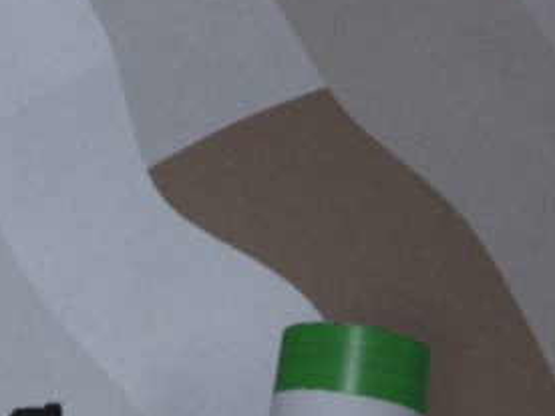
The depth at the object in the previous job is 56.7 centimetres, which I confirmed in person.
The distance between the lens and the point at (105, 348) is 19.4 centimetres.
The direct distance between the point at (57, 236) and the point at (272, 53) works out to 5.8 centimetres.
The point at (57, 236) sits 20.1 centimetres from the camera.
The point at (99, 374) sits 19.3 centimetres from the camera.
